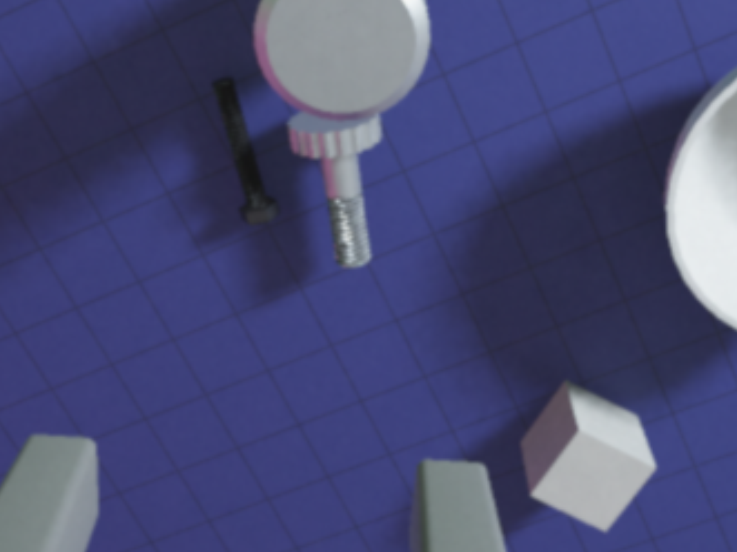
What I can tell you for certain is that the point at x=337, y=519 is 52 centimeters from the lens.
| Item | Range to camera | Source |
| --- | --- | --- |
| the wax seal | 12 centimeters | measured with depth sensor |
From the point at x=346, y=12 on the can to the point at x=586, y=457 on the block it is 24 centimeters.
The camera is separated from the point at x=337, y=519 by 52 centimeters.
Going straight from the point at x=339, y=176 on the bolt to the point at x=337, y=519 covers 18.2 centimeters.
